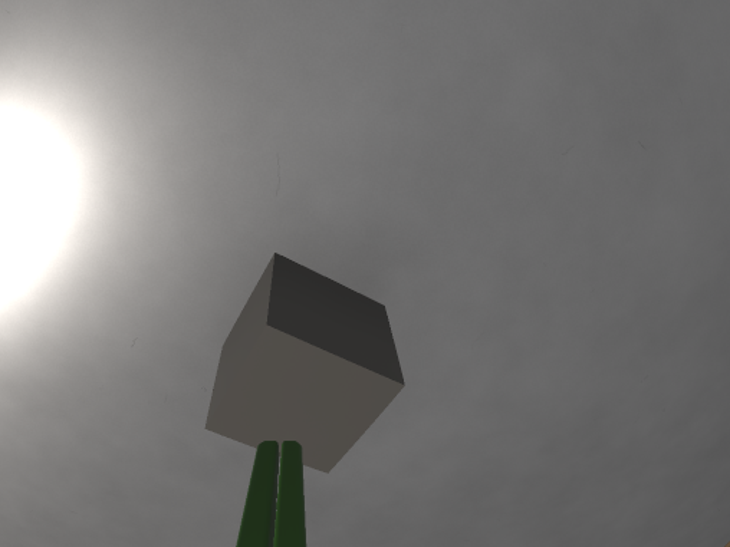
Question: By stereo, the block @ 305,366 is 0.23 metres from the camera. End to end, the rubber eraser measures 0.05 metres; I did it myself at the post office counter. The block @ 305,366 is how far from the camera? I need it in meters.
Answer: 0.23 metres.

